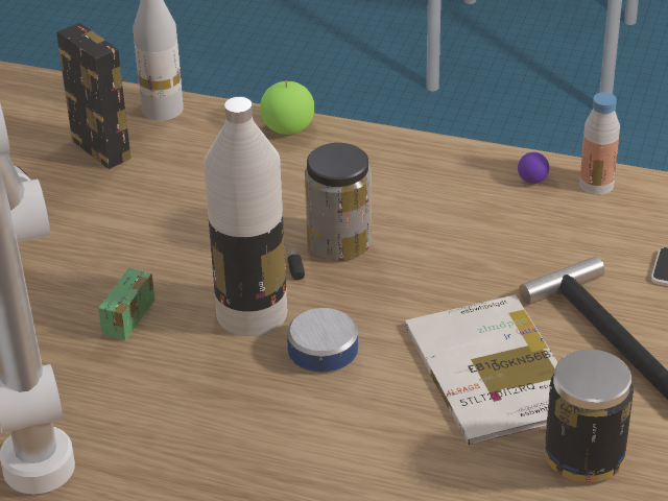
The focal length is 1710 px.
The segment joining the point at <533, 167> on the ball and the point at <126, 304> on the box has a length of 0.59 metres.
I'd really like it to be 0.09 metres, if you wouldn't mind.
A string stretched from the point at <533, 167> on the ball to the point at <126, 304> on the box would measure 0.59 metres.
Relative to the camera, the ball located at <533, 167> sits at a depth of 2.28 metres.
